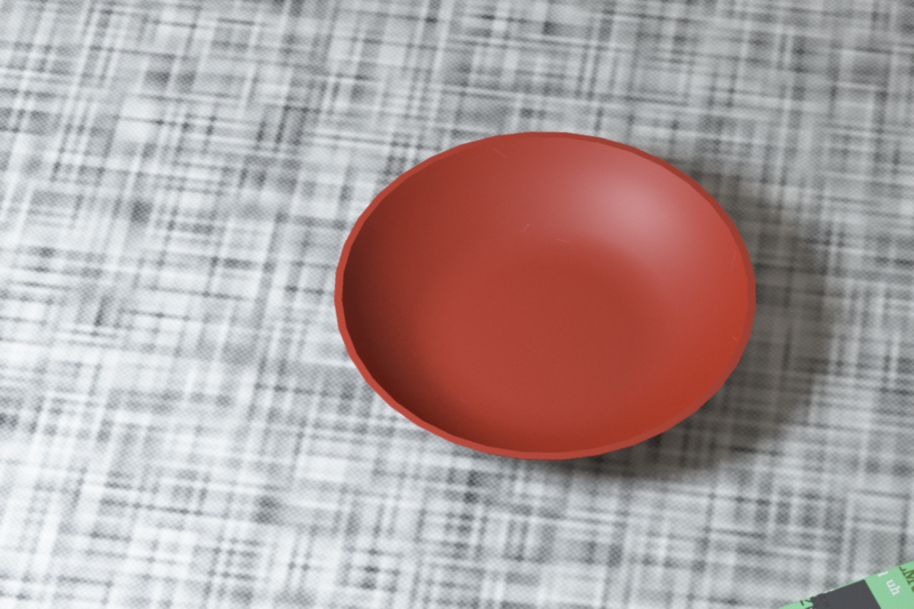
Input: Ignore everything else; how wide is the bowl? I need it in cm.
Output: 16 centimetres
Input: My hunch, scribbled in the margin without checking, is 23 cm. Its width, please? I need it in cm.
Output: 16 centimetres
